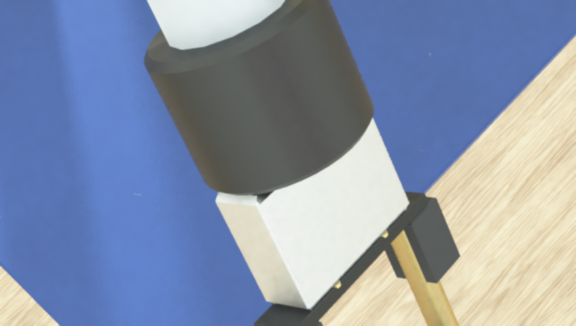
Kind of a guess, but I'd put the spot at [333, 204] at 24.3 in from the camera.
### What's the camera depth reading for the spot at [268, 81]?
16.8 in.

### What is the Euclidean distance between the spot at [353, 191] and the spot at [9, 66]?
13.7 in.

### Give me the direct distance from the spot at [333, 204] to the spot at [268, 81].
2.9 in.

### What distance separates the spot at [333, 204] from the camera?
18.8 in.

